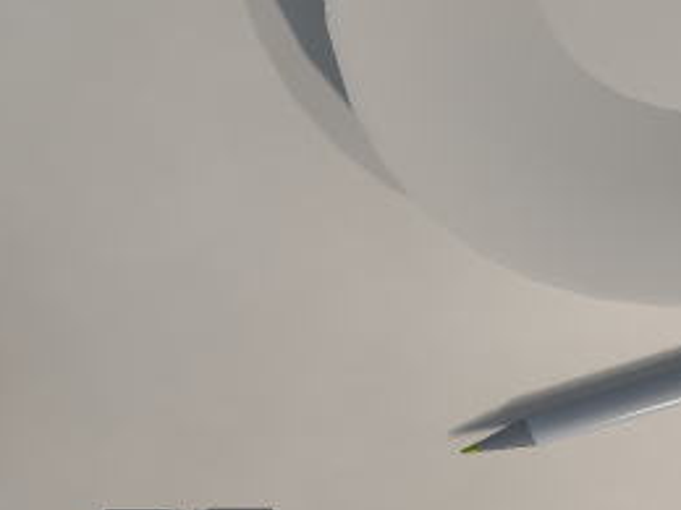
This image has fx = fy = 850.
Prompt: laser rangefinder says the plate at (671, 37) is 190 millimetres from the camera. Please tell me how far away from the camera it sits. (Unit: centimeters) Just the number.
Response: 19

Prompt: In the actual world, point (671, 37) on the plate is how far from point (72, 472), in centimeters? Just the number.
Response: 18.8

